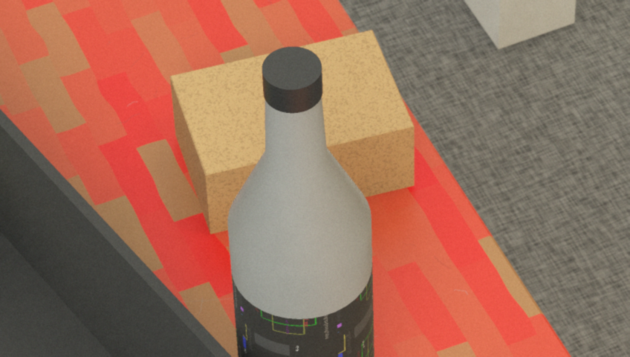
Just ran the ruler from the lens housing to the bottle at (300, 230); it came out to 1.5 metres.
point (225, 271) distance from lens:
1.77 metres
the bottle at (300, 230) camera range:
1.5 metres
